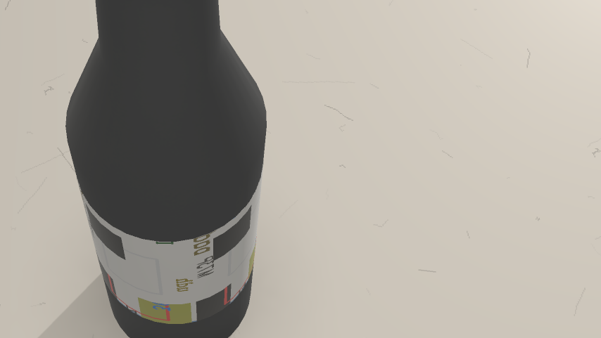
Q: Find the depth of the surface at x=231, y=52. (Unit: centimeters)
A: 27 centimeters
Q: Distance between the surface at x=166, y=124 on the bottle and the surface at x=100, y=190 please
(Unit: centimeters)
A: 4 centimeters
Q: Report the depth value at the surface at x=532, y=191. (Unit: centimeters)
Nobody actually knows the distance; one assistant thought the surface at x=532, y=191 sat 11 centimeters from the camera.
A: 45 centimeters
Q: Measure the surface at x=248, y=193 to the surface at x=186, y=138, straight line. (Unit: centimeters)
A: 4 centimeters
